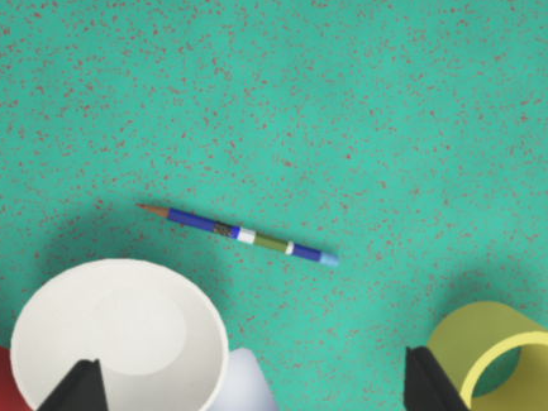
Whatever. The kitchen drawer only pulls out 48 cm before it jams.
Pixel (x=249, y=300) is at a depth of 26.1 cm.
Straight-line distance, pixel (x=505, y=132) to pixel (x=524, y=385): 19.4 cm.
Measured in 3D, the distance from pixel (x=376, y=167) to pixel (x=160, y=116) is 14.3 cm.
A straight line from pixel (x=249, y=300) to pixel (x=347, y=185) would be 10.4 cm long.
